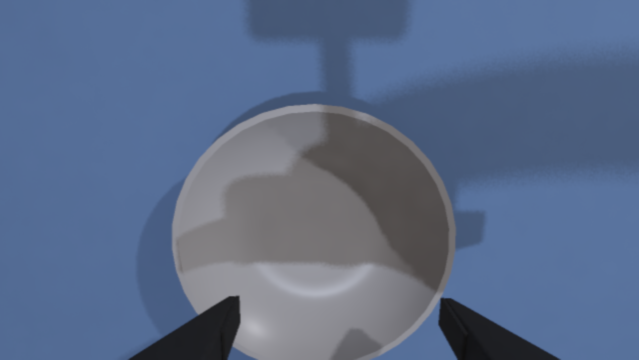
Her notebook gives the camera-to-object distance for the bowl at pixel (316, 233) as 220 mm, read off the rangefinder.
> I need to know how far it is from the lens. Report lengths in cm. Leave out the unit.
22
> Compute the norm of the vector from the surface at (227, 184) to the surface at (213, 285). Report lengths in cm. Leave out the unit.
6.2
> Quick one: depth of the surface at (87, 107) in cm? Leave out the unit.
20.7
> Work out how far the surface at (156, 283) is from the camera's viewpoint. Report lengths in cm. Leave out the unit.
23.2
